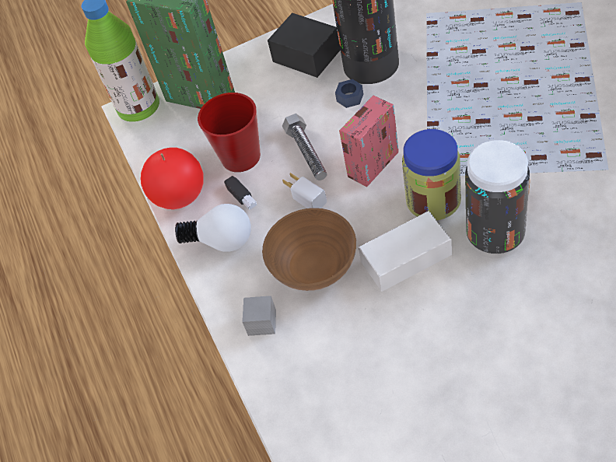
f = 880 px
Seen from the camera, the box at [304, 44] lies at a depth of 117.2 cm.
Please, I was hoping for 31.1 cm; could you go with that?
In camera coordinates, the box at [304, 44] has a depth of 117.2 cm.
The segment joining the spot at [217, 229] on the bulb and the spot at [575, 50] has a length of 53 cm.
